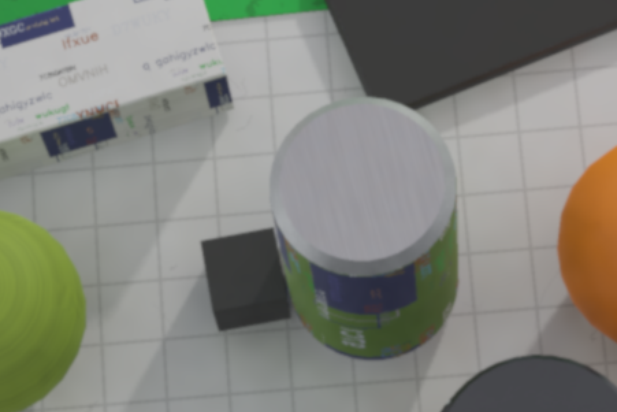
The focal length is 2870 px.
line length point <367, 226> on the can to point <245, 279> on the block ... 4.2in.
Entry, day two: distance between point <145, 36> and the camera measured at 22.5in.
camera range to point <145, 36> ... 22.5in.
